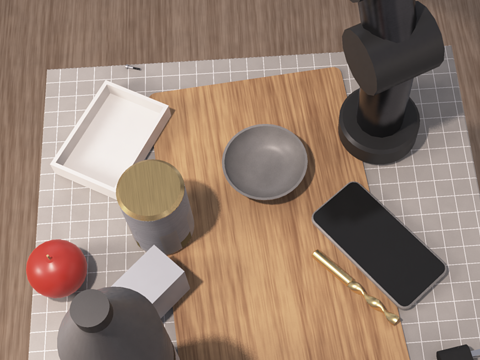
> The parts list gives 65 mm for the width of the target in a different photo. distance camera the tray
1050 mm
